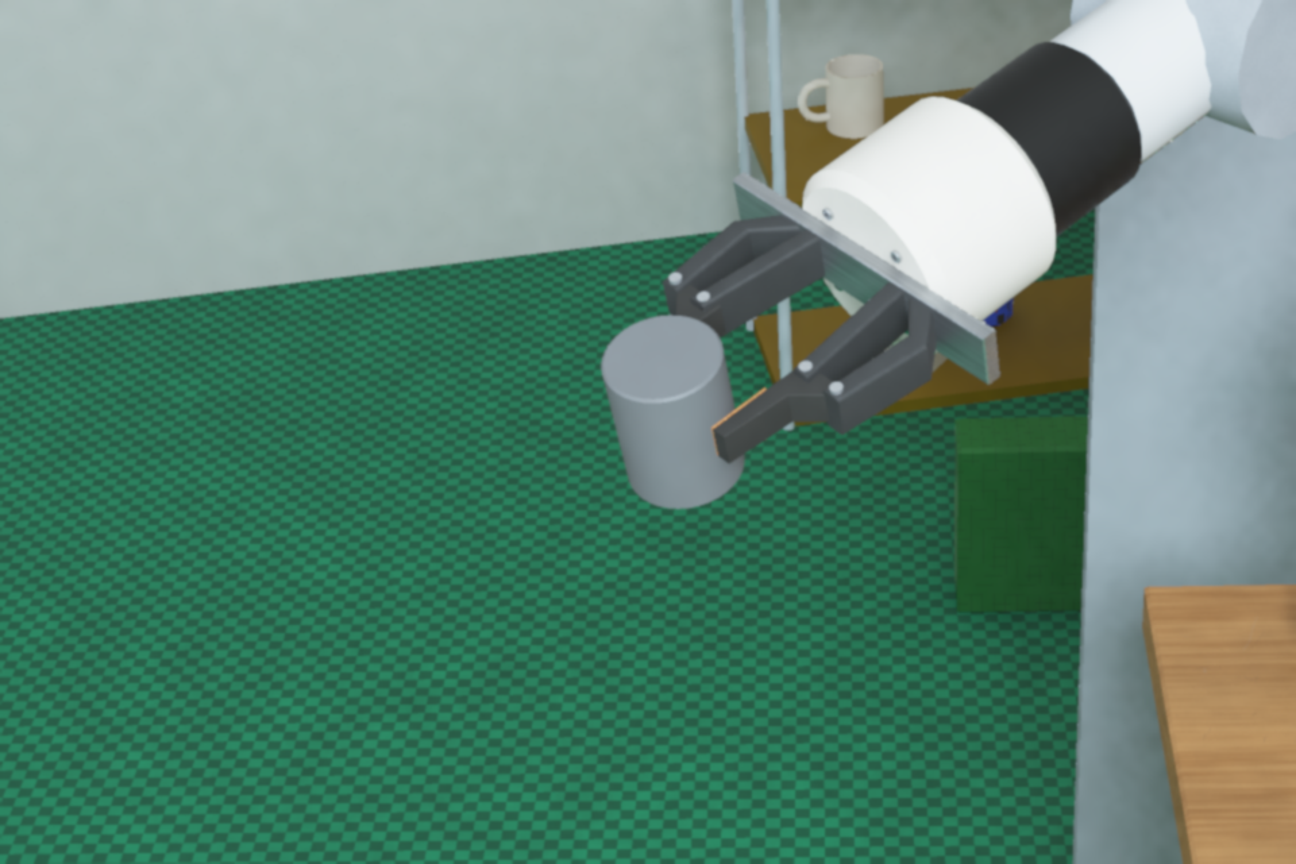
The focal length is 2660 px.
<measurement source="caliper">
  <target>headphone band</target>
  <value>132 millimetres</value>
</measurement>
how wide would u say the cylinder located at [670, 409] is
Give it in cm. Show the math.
Distance ≈ 87.7 cm
Edge pixels: (616, 426), (732, 397)
Size in pixels = √((732 - 616)² + (426 - 397)²) = 120 px
Physical size = distance × size in pixels / focal length = 87.7 × 120 / 2660 = 4.0 cm
